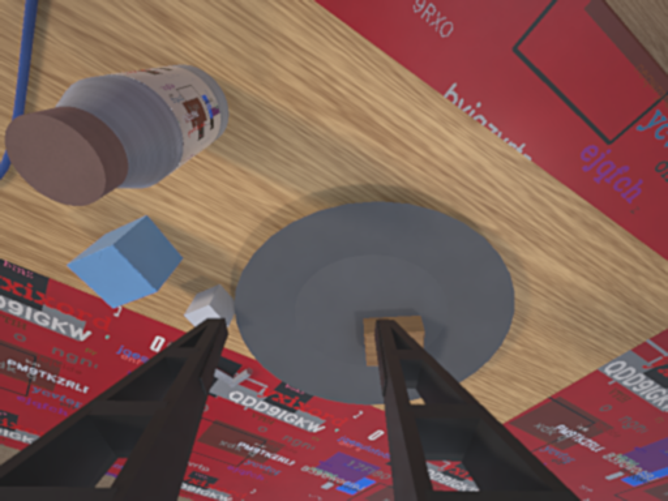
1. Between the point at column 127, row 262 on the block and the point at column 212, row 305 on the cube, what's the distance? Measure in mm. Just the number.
67
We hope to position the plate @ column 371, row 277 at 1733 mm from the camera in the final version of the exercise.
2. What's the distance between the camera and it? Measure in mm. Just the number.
250
